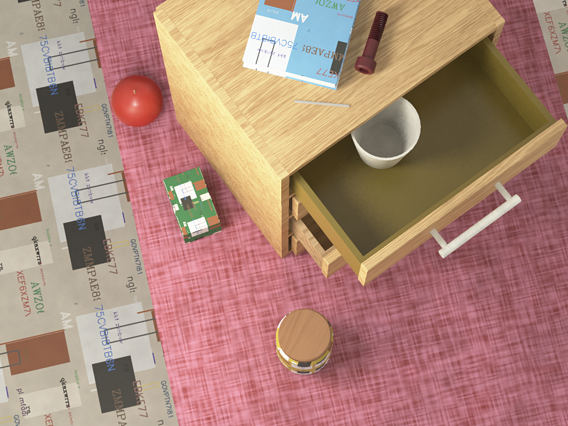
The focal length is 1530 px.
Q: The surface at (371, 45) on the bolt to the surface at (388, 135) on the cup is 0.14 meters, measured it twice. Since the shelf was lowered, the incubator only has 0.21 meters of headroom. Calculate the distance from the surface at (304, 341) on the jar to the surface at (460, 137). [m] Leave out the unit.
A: 0.36
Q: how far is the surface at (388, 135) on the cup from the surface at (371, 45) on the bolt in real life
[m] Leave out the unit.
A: 0.14
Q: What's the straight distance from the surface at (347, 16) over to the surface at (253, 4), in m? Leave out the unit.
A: 0.12
